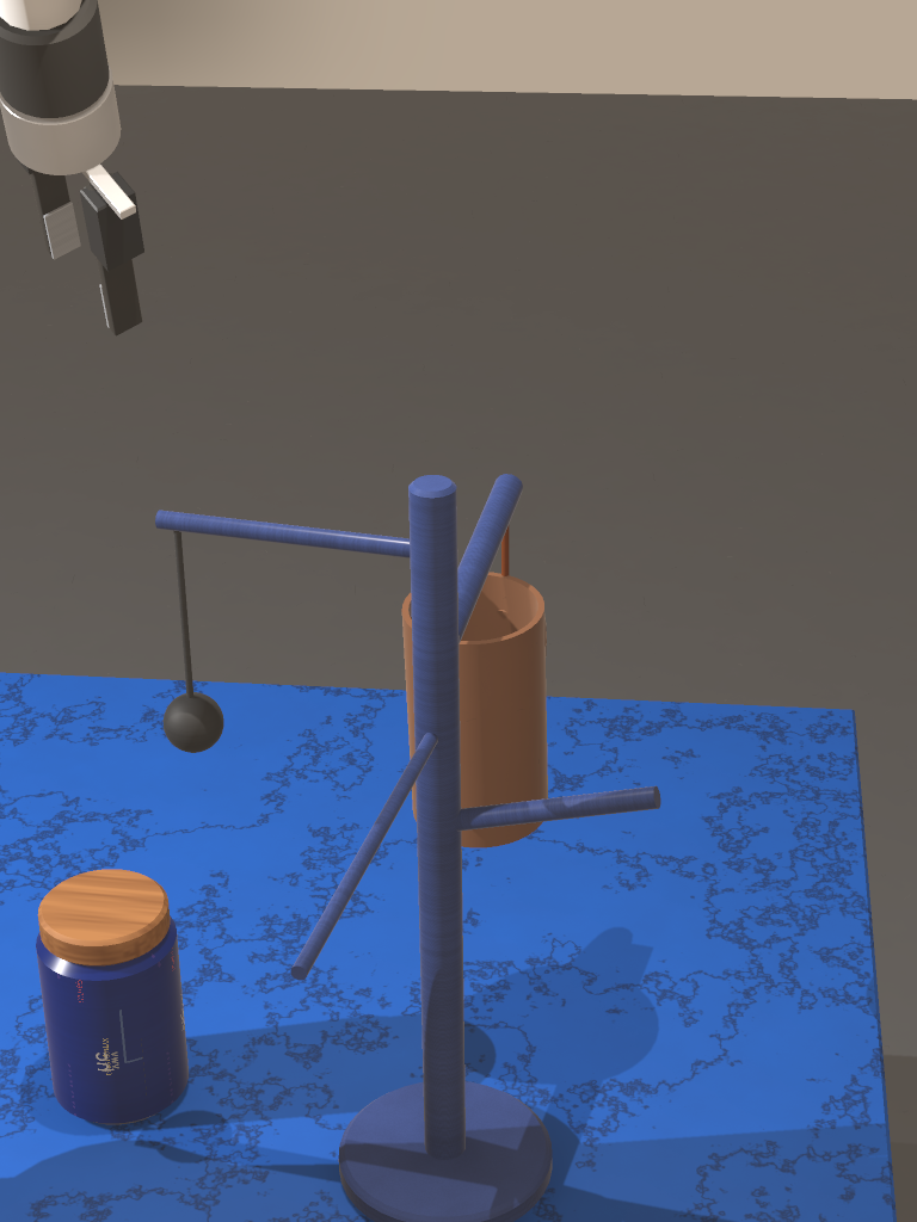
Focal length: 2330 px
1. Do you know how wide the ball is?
It's about 2.6 cm across.
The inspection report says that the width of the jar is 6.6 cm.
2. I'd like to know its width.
6.6 cm
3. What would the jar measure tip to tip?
12.5 cm end to end.
